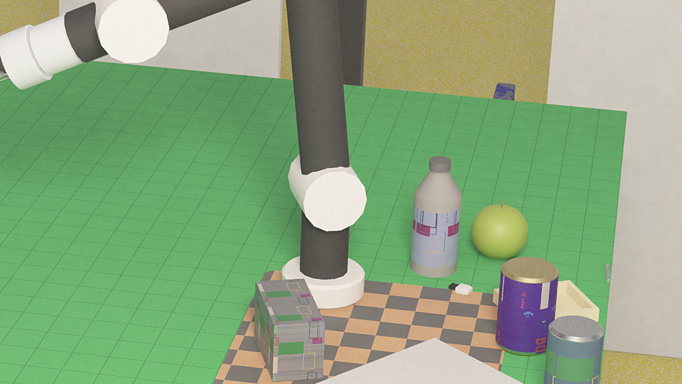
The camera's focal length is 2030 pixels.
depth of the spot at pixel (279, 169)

10.3 ft

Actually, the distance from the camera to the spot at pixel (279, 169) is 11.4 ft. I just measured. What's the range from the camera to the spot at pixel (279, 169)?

11.4 ft

